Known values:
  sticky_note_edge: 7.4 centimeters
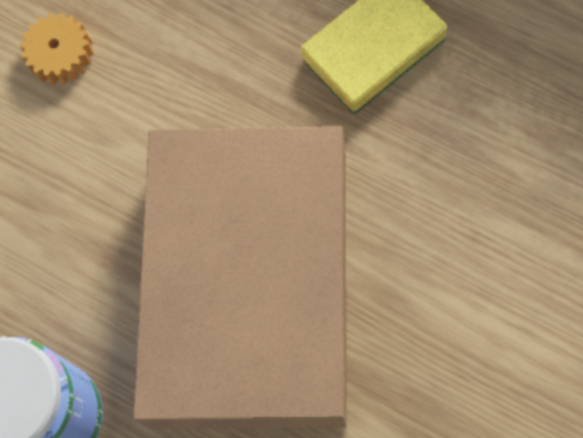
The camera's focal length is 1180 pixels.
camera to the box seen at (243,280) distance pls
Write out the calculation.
Actual size ≈ 20.8 cm
Opposite edges: (238, 129), (240, 428)
Size in the image = sqrt((240 - 238)^2 + (428 - 129)^2) = 299 px
Distance from the camera = focal length * actual size / size in the image = 1180 * 20.8 / 299 = 82.1 cm
